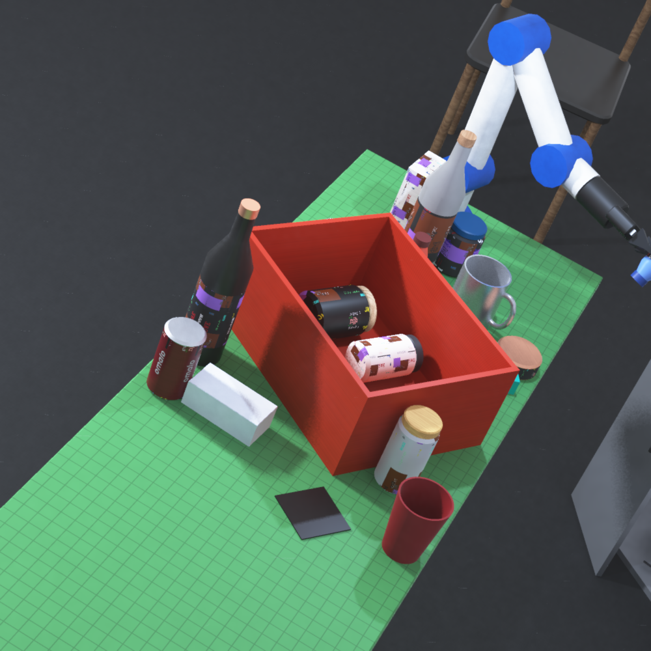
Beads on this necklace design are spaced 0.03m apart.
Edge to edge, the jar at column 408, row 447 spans 0.07m.
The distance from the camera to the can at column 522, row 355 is 2.86m.
